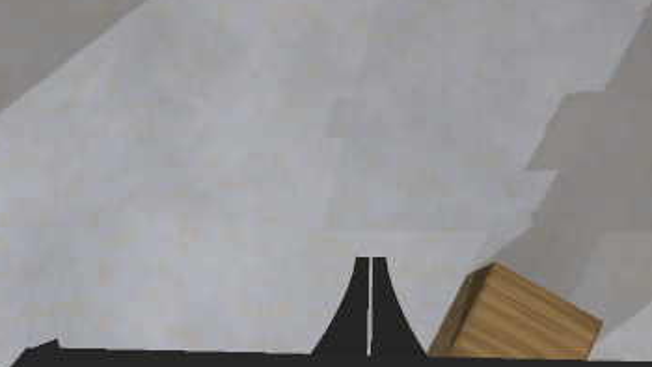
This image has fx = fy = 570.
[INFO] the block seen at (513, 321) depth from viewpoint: 152 mm
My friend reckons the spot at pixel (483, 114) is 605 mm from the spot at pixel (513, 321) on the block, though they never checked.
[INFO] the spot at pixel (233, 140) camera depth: 218 mm
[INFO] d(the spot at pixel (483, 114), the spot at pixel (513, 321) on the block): 91 mm
